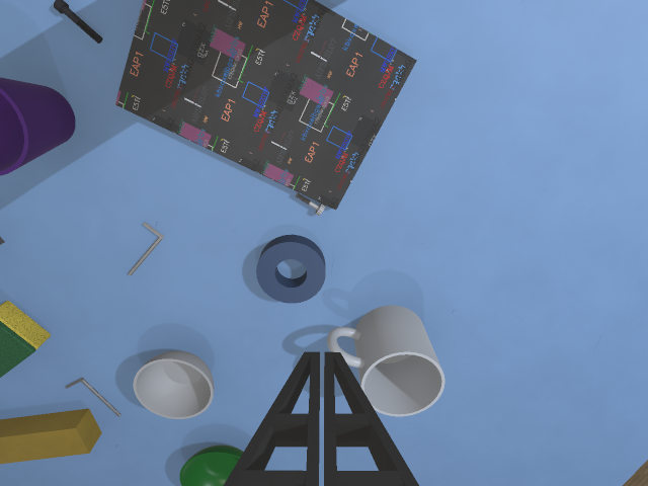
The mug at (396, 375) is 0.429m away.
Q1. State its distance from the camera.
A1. According to the information above, 0.429m.

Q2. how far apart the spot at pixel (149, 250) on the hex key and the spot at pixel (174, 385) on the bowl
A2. It comes to 0.174m.

